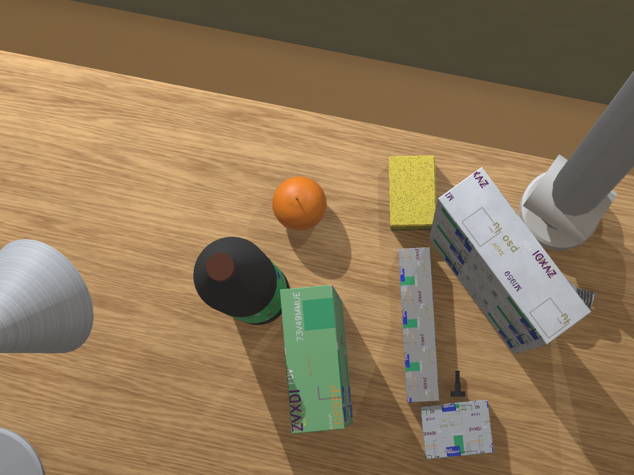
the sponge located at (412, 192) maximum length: 9.9 centimetres
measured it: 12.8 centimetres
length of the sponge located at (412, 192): 12.8 centimetres
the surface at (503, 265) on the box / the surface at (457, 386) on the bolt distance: 41.6 centimetres
